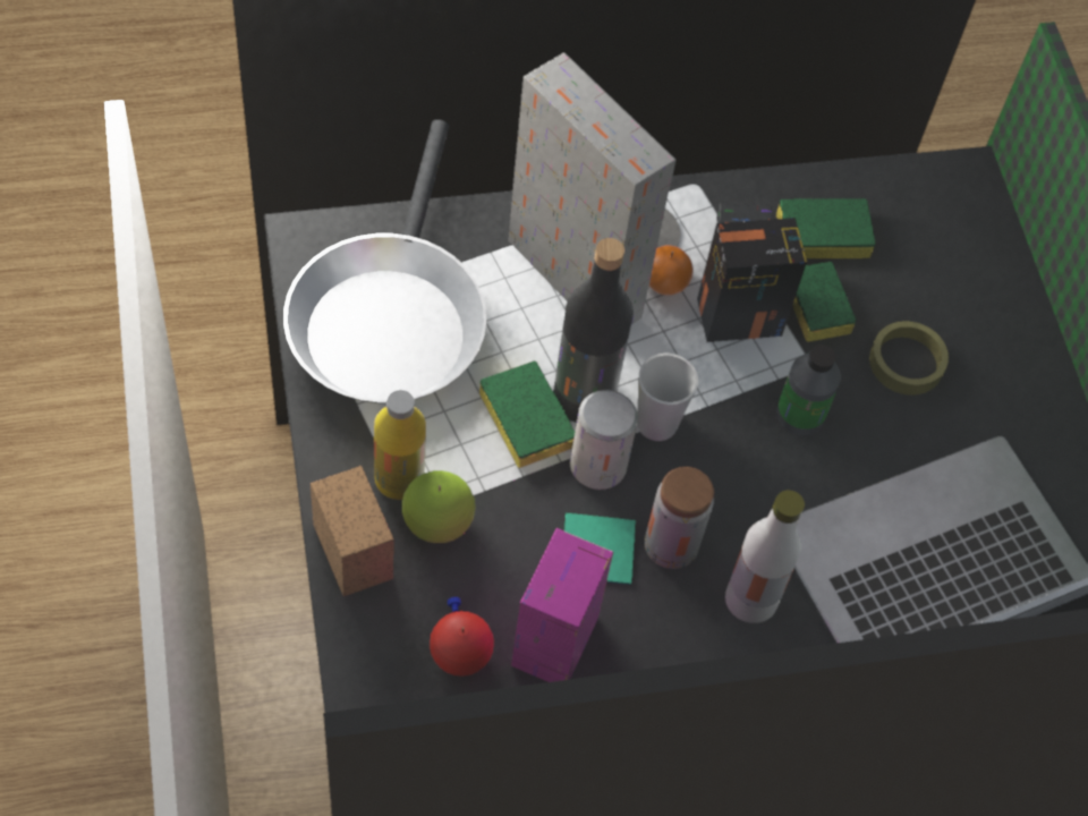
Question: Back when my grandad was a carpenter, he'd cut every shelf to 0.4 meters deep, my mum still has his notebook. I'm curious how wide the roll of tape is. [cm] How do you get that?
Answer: Distance: about 224.5 cm
Edge pixels: (875, 341), (942, 375)
Apparent size = sqrt((942 - 875)^2 + (375 - 341)^2) = 75 px
Focal length: about 1830 px
Physical size = distance * apparent size / focal length = 224.5 * 75 / 1830 = 9.2 cm
